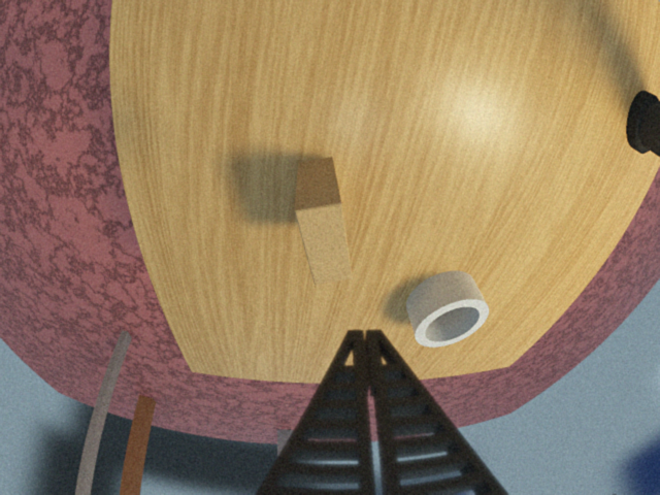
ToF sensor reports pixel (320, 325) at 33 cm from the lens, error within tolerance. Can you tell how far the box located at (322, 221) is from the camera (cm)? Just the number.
15.2
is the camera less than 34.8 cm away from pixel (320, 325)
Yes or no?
yes
